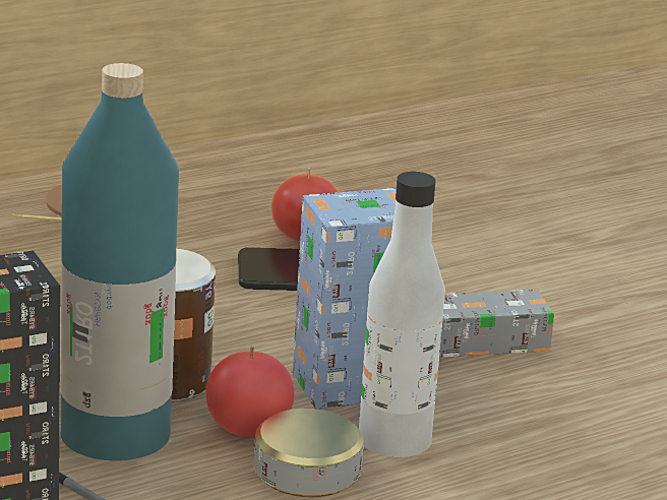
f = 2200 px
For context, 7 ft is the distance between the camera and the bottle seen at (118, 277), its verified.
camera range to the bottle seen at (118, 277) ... 7 ft
